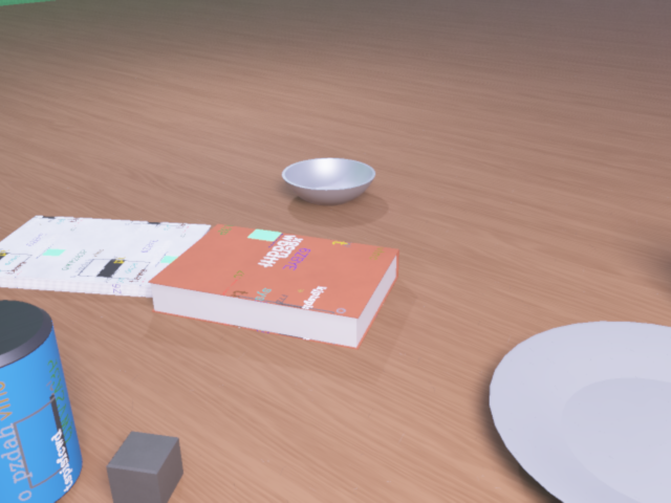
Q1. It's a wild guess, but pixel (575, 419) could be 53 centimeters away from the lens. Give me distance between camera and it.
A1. 47.4 centimeters

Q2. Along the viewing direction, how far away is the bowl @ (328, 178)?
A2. 88.3 centimeters

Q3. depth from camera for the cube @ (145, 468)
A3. 39.9 centimeters

